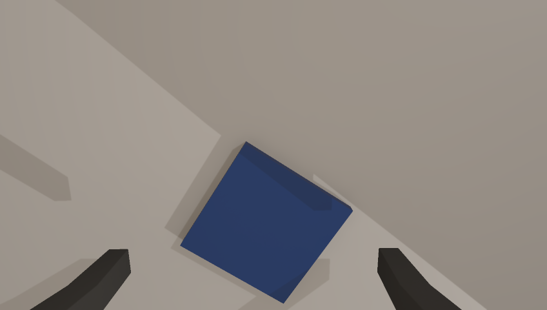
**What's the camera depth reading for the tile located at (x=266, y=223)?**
5.2 inches

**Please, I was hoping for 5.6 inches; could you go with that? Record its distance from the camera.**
5.2 inches

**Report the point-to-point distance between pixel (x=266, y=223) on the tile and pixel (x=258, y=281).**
1 inch

